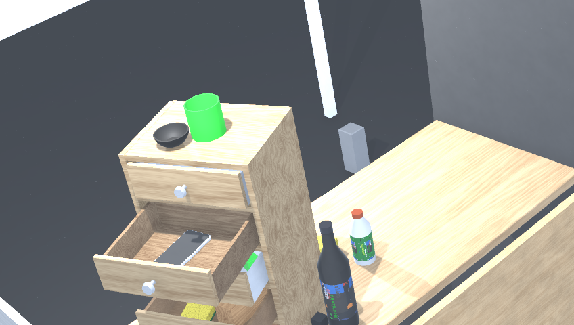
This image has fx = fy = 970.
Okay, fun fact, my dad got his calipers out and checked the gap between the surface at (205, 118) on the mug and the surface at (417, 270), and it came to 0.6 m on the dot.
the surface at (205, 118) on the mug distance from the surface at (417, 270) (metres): 0.6
